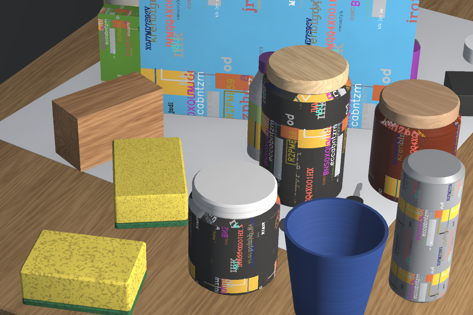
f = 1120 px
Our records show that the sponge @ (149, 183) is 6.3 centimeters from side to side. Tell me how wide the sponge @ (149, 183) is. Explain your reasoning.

Real size = 6.3 cm (given)
No estimate is needed, so the answer is 6.3 cm.
